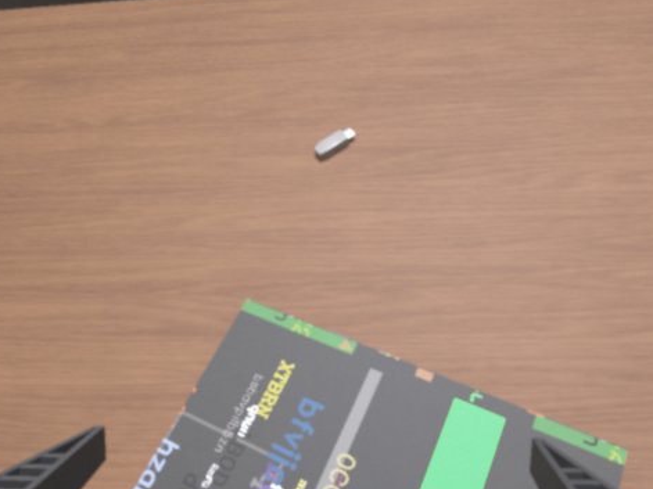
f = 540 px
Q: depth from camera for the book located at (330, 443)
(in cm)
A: 27.4 centimeters.
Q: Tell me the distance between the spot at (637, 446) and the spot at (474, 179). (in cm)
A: 19.4 centimeters.
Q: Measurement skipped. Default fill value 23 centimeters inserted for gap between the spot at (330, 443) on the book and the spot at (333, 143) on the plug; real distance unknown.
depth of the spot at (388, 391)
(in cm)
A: 28.3 centimeters.
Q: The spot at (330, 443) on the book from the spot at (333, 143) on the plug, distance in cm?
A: 22.1 centimeters.
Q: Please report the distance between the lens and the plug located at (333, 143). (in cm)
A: 40.7 centimeters.
